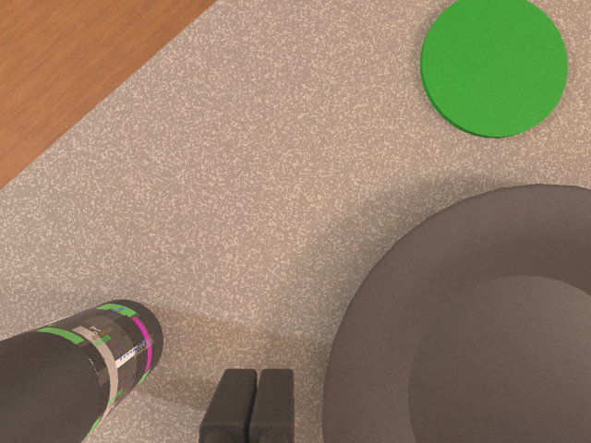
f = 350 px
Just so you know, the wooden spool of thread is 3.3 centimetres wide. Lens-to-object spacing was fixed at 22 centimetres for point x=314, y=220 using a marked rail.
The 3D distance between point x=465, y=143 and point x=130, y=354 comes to 23 centimetres.
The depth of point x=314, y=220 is 22 centimetres.
